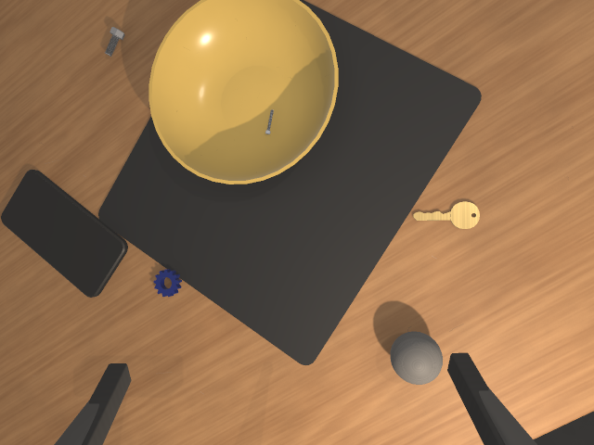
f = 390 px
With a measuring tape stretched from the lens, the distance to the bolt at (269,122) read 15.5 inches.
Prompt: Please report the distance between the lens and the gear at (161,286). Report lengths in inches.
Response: 16.5

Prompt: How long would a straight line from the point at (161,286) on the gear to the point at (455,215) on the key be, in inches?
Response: 12

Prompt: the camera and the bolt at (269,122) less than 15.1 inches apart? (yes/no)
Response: no

